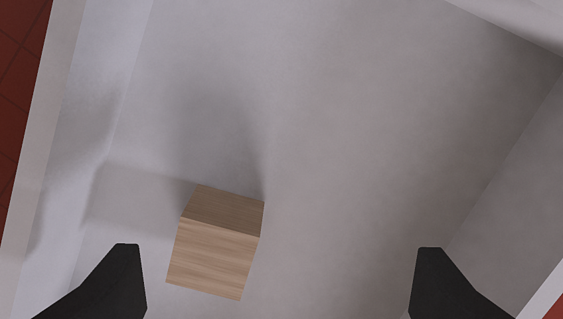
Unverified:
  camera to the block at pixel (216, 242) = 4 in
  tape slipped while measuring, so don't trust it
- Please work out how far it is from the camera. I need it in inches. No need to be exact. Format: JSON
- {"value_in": 6}
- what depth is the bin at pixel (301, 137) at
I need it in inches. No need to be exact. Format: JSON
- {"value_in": 6}
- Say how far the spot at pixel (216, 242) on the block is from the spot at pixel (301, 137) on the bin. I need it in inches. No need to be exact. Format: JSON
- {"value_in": 2}
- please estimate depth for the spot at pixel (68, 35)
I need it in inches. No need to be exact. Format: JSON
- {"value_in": 4}
